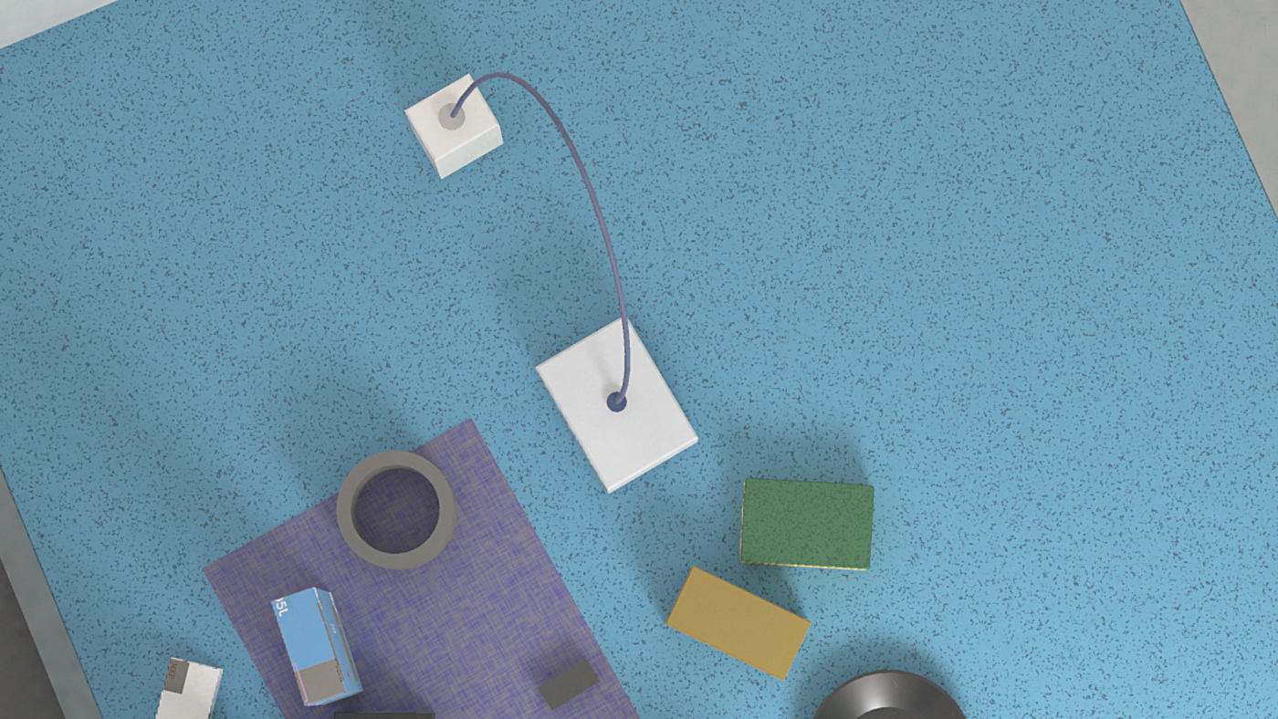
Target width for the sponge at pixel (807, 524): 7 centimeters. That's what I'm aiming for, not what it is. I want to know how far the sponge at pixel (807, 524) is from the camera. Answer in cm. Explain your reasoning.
Actual span ≈ 7.3 cm
Endpoints: (804, 566), (809, 481)
Span in pixels = √((809 − 804)² + (566 − 481)²) = 85 px
Focal length ≈ 3330 px
Depth = focal length × actual span ÷ span in pixels = 3330 × 7.3 ÷ 85 = 286.0 cm
